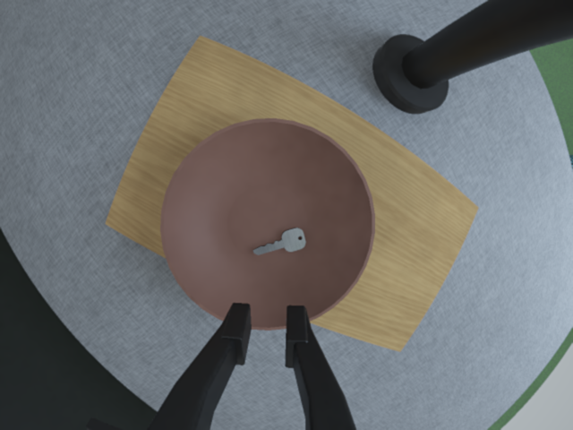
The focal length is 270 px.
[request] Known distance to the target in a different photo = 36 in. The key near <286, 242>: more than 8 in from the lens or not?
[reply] Yep.
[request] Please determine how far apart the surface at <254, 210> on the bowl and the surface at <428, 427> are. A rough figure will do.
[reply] 20 in.
